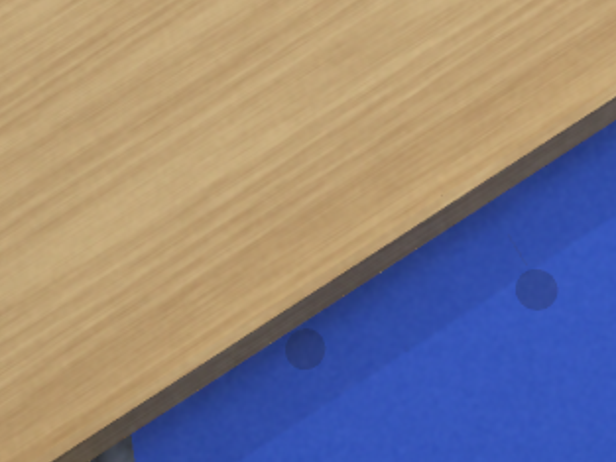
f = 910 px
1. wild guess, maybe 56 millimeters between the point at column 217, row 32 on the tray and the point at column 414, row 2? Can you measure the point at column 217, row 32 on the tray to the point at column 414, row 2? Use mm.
48 millimeters
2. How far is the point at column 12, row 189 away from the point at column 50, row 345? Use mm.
39 millimeters
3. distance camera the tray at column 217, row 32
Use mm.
218 millimeters
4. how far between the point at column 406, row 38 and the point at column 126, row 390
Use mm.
100 millimeters
